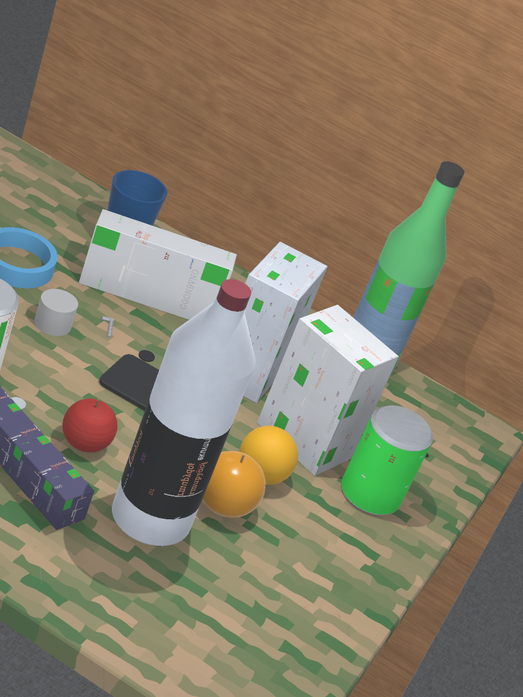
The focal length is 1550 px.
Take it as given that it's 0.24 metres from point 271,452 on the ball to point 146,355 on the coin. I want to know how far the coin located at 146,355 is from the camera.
1.85 metres.

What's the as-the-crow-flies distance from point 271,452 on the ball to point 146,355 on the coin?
0.24 metres.

